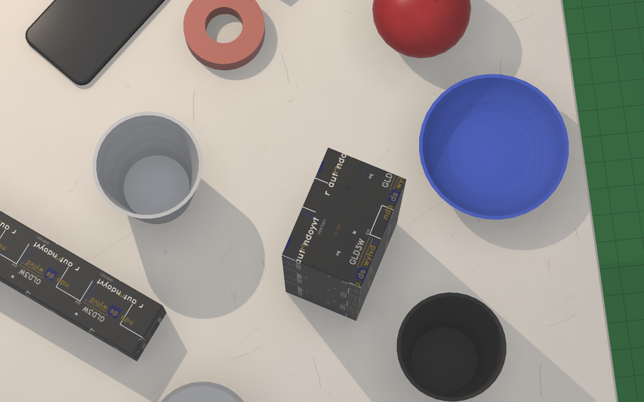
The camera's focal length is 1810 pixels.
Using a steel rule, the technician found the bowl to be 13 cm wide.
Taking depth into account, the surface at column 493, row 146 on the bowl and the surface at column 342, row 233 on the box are 25 cm apart.
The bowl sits 161 cm from the camera.
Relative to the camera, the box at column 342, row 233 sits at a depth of 141 cm.
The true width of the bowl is 13 cm.
